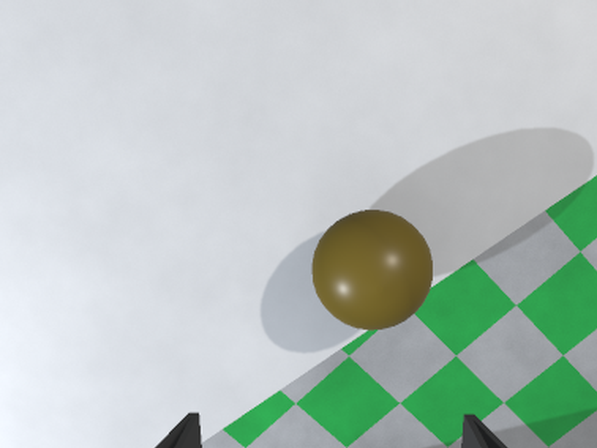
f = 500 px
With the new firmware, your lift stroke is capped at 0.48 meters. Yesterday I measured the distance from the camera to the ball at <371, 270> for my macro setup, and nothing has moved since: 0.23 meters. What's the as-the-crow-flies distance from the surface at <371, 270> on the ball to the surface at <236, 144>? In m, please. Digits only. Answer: 0.11
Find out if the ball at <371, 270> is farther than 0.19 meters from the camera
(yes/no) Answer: Yes
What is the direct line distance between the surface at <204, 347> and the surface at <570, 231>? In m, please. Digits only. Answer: 0.23
